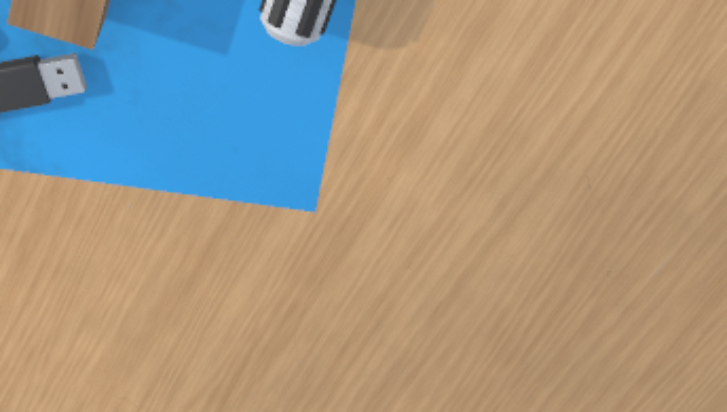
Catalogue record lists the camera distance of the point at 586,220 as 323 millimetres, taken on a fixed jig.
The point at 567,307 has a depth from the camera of 338 millimetres.
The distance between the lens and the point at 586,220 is 323 millimetres.
